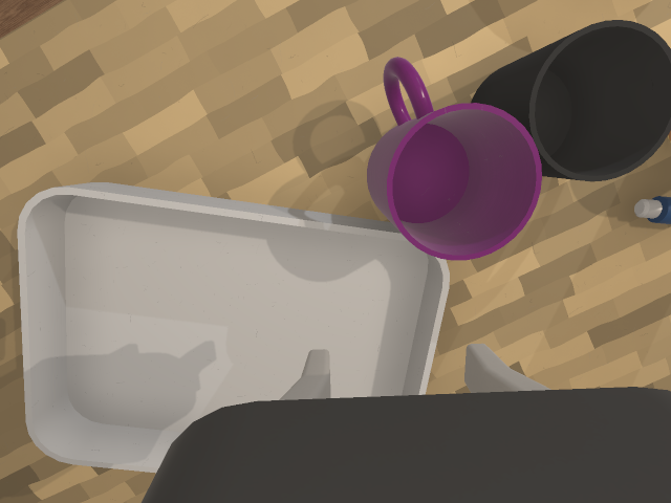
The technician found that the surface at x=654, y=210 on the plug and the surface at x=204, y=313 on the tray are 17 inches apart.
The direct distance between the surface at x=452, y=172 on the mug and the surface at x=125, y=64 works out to 12 inches.
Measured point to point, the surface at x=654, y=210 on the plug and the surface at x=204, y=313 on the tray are 17 inches apart.
